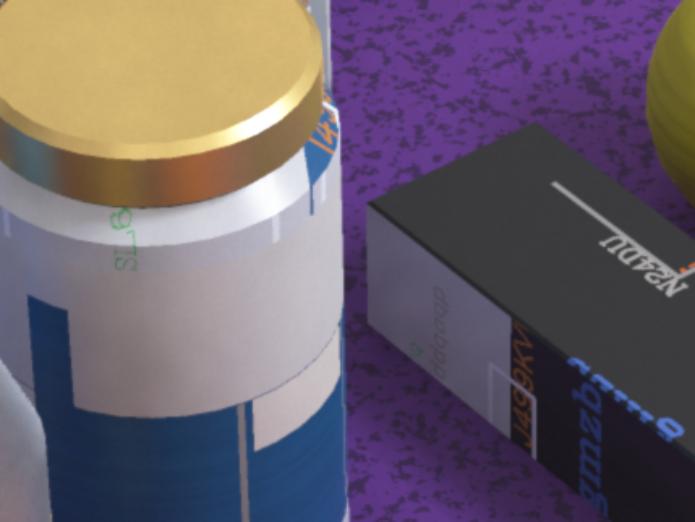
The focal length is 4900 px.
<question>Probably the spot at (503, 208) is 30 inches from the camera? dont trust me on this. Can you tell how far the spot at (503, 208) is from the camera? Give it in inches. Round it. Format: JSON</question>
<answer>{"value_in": 41}</answer>
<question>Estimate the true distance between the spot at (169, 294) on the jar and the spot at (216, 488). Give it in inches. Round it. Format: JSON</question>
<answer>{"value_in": 2}</answer>
